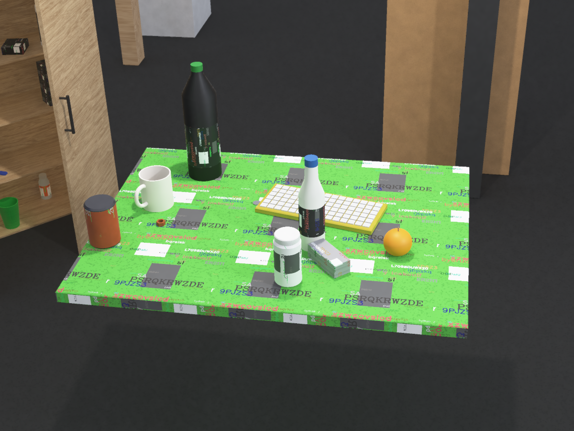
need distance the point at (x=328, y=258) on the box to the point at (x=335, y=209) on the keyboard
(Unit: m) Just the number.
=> 0.24
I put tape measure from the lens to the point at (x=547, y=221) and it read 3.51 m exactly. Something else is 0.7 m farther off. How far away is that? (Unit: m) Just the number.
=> 4.21
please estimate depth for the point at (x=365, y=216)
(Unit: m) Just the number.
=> 2.22
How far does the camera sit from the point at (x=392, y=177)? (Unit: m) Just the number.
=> 2.41
